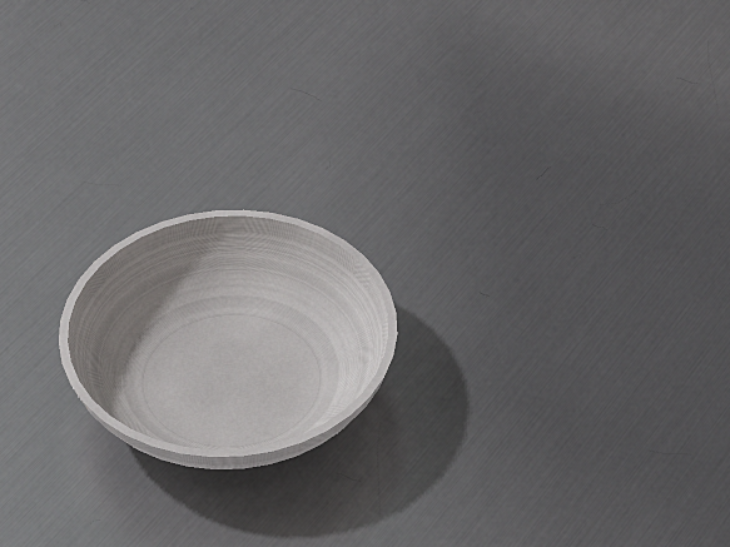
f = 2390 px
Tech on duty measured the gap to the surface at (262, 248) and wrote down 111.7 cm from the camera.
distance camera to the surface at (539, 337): 111.2 cm
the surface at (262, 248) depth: 111.7 cm
